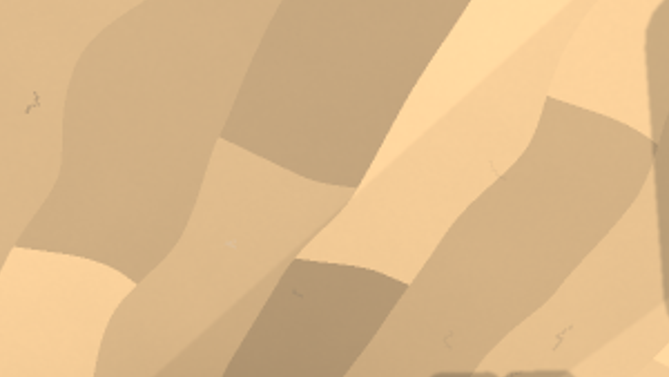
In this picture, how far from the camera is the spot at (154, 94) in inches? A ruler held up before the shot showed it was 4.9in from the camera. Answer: 4.9in
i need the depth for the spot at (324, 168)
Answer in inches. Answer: roughly 5in
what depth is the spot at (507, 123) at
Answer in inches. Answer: roughly 4.9in
